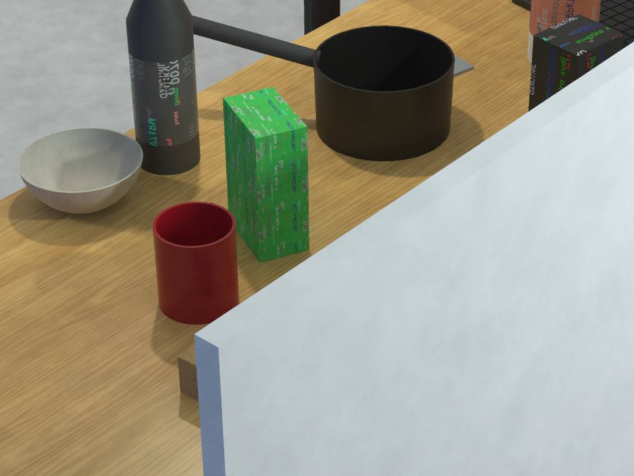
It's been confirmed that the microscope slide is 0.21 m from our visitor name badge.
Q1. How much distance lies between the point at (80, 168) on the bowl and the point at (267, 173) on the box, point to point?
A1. 0.3 m.

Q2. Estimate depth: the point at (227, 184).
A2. 1.88 m.

